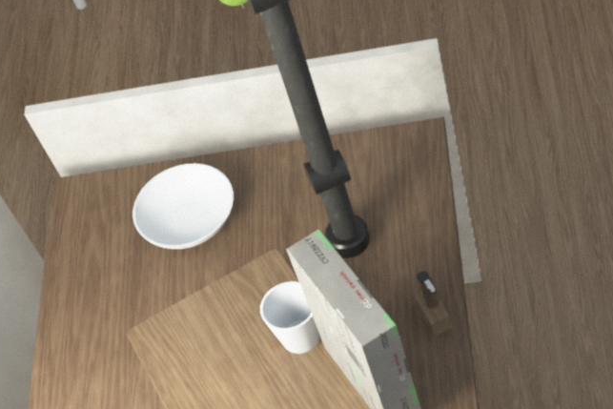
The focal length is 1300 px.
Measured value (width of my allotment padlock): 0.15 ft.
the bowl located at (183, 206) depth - 7.6 ft
